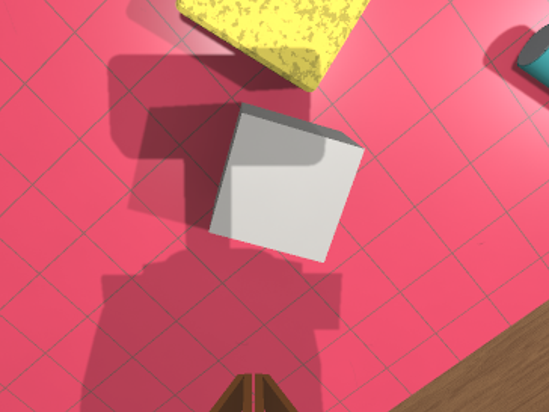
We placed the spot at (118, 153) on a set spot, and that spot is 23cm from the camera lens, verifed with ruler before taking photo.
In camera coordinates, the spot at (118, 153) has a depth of 23cm.
